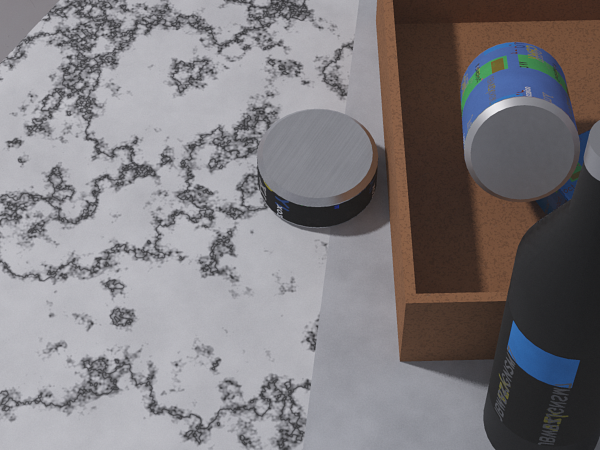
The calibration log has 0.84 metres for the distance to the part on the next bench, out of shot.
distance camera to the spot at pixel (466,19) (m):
1.19
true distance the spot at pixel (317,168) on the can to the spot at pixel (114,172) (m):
0.15
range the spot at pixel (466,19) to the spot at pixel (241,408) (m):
0.37
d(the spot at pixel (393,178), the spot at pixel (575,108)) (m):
0.18
